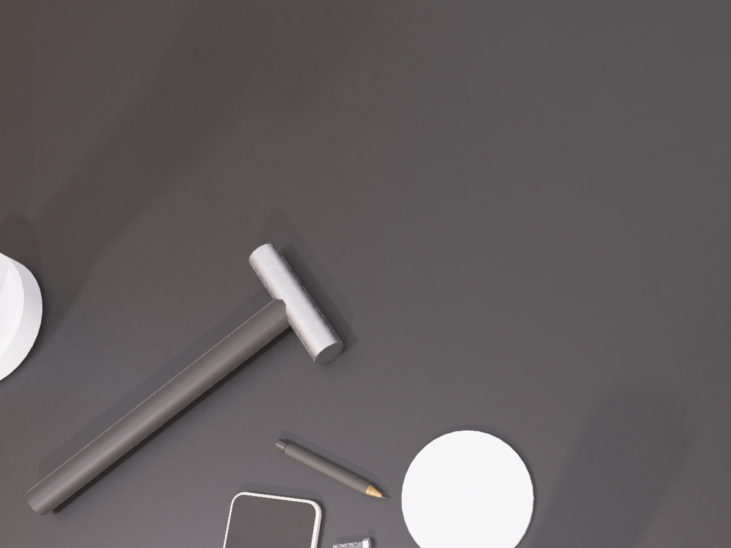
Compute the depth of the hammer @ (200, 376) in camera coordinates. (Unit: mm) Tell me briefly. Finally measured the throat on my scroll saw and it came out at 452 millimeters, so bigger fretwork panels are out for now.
The depth of the hammer @ (200, 376) is 814 millimeters.
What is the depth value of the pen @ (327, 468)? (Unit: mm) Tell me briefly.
Seen from the camera, the pen @ (327, 468) lies at a depth of 770 millimeters.
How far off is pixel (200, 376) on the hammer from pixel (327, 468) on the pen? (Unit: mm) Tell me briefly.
The distance from pixel (327, 468) on the pen to pixel (200, 376) on the hammer is 132 millimeters.
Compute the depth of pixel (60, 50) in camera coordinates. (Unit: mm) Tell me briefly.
The range from the camera to pixel (60, 50) is 1012 millimeters.
